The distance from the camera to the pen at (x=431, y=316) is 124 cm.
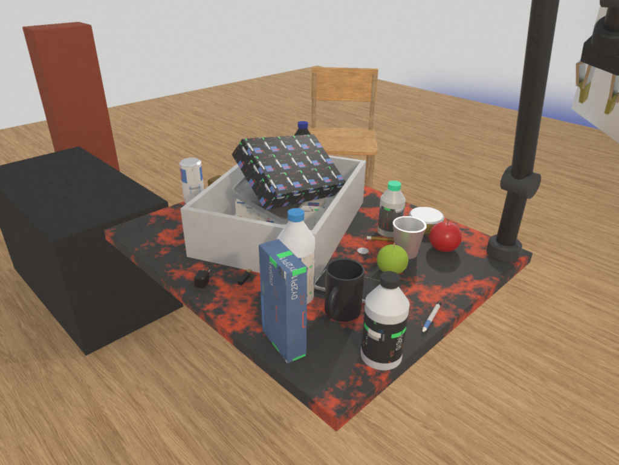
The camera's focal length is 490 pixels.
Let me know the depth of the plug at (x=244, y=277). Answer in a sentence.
That's 137 cm.
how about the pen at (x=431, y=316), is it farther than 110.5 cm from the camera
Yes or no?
yes
